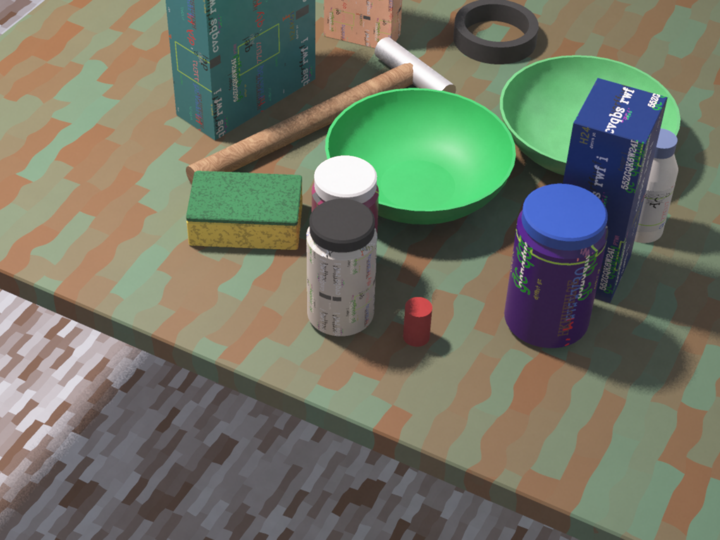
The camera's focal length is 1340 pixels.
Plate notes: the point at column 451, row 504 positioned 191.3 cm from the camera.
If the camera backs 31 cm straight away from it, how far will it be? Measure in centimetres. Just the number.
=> 222.3
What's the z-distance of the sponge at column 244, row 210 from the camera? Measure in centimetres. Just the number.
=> 129.9
